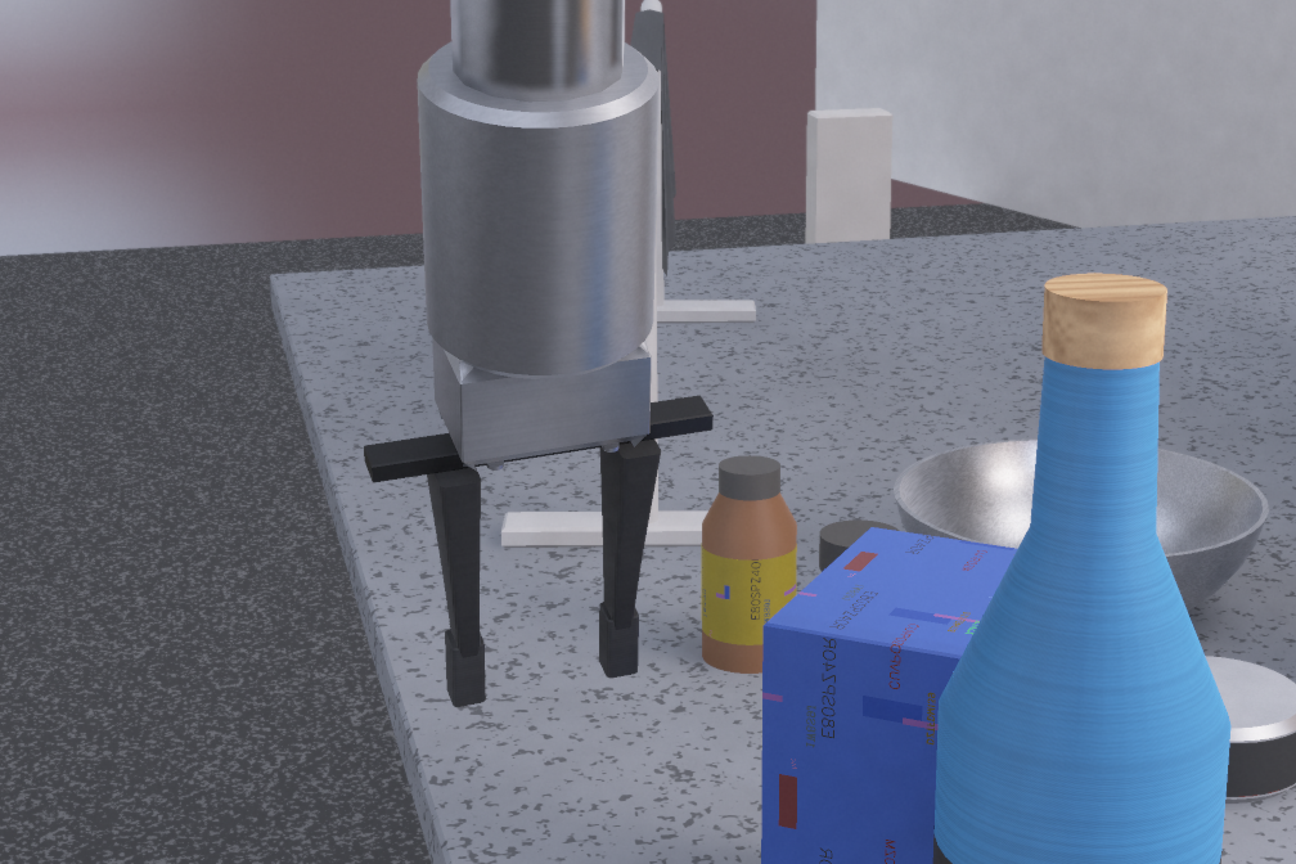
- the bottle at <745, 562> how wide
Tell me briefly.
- Looks like 4.5 centimetres.
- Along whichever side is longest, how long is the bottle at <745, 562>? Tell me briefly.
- Around 10.6 centimetres, longest side.
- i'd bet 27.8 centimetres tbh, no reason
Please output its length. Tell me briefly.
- Approximately 10.6 centimetres.
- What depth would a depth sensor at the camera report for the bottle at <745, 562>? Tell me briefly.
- Estimated at 103.9 centimetres.
